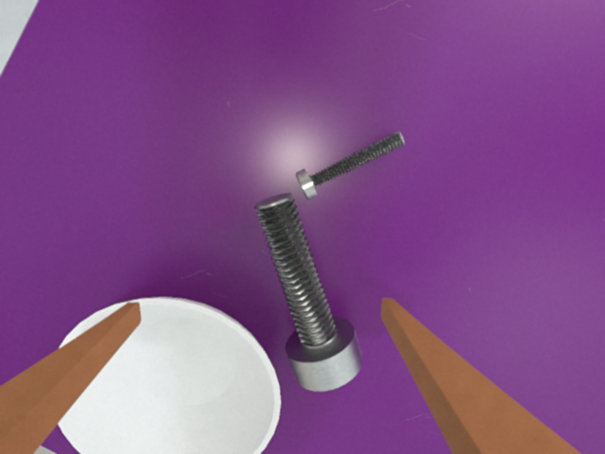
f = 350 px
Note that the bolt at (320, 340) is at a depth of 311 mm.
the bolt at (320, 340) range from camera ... 311 mm.
